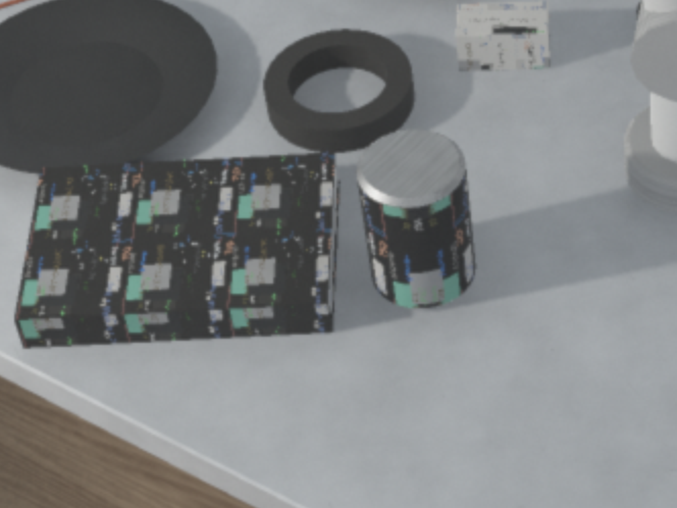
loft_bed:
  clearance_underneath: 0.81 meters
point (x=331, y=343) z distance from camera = 1.55 meters
